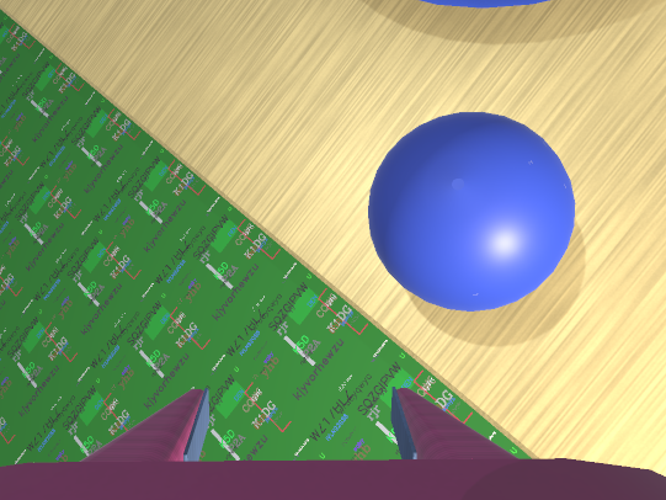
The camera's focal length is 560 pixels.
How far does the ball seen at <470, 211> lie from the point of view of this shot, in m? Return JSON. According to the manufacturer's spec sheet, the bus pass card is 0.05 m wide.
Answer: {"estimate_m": 0.16}
